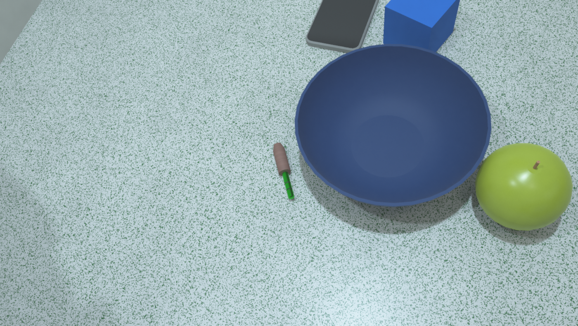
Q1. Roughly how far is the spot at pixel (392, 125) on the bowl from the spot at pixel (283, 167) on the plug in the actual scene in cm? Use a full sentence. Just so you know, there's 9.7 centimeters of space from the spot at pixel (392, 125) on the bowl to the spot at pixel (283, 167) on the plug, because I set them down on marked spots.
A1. The straight-line distance between the spot at pixel (392, 125) on the bowl and the spot at pixel (283, 167) on the plug is 9.7 centimeters.

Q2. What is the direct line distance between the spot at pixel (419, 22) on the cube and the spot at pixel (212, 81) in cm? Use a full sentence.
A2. Taking depth into account, the spot at pixel (419, 22) on the cube and the spot at pixel (212, 81) are 19 centimeters apart.

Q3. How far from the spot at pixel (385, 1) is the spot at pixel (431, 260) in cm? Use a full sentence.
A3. The direct distance between the spot at pixel (431, 260) and the spot at pixel (385, 1) works out to 25.7 centimeters.

